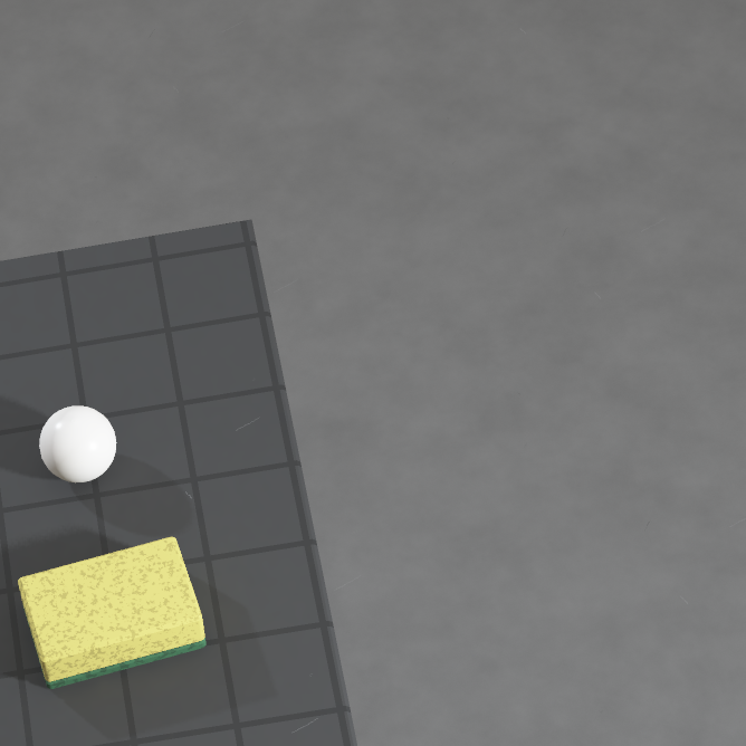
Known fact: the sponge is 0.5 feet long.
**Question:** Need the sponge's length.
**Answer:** 0.5 feet

